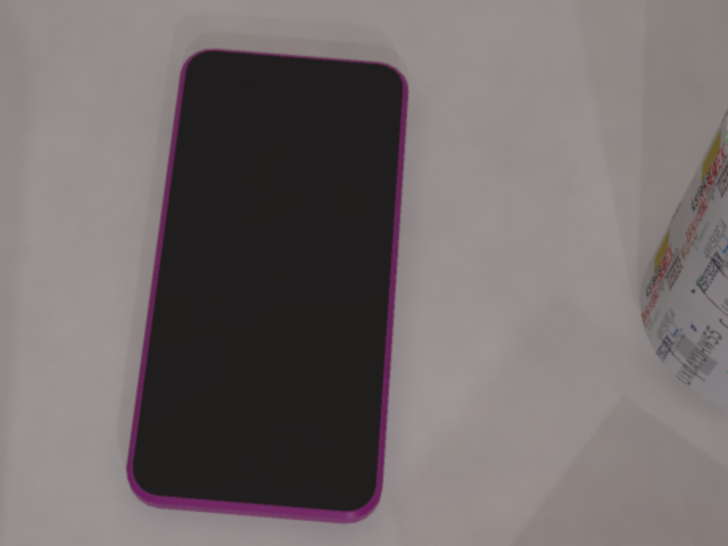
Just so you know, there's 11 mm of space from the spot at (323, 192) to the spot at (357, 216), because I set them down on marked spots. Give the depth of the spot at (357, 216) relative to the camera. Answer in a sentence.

The camera is separated from the spot at (357, 216) by 398 mm.

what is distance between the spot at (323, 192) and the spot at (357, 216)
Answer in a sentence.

The distance from the spot at (323, 192) to the spot at (357, 216) is 11 mm.

